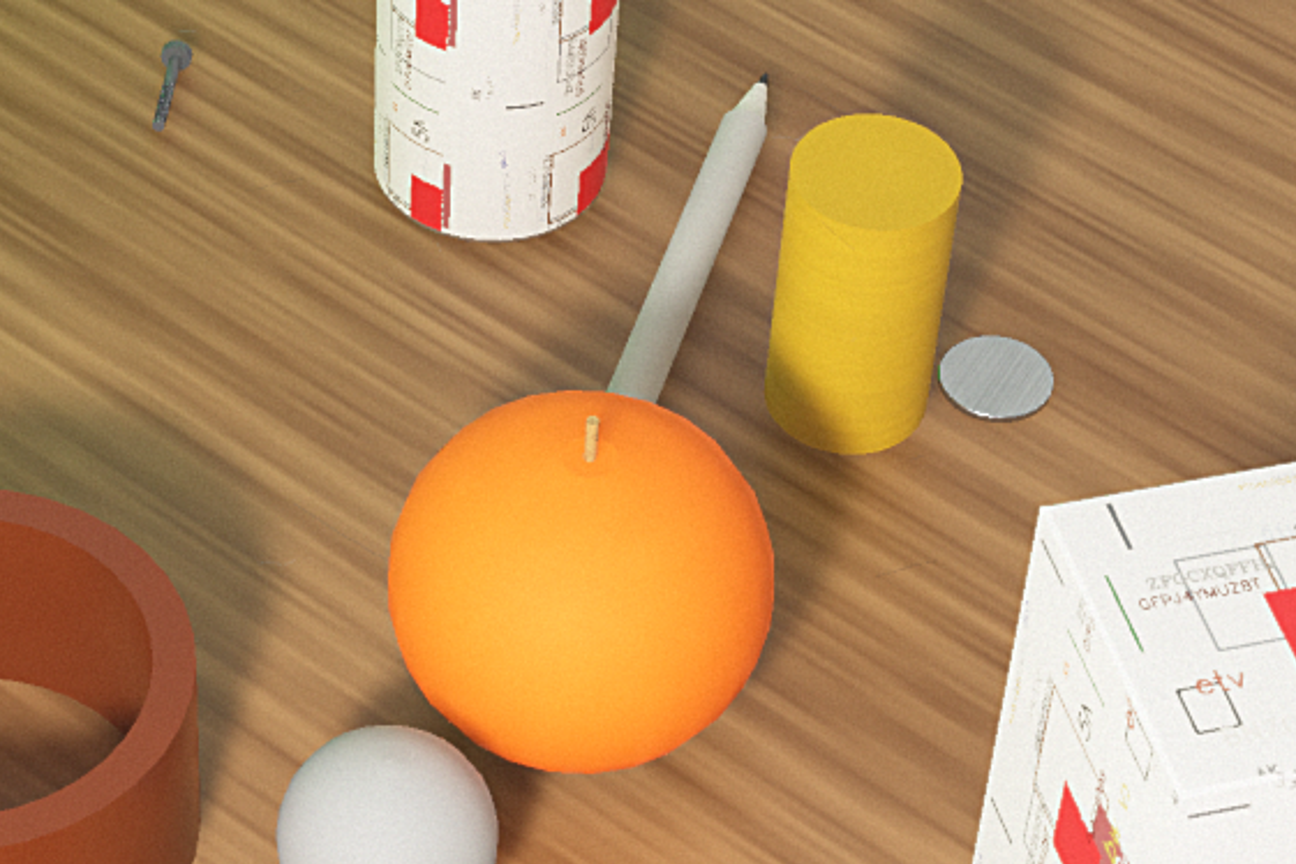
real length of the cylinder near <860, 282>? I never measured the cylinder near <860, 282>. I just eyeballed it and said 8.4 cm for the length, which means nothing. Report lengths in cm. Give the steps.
Depth ≈ 92.0 cm
Edge pixels: (841, 450), (883, 116)
Apparent size = √((883 - 841)² + (450 - 116)²) = 337 px
Focal length ≈ 4340 px
True size = depth · apparent size / focal length = 92.0 · 337 / 4340 = 7.1 cm
